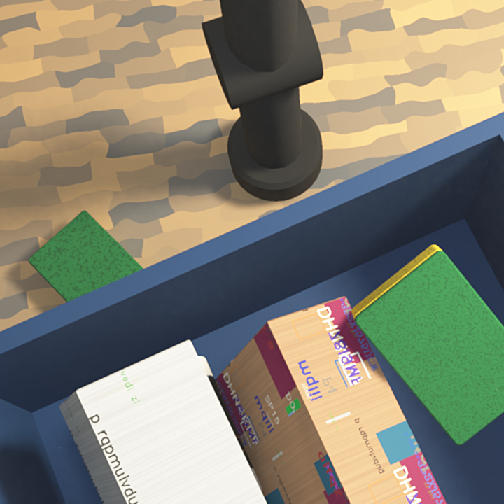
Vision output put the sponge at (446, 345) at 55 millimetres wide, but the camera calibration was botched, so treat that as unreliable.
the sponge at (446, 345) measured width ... 69 millimetres.
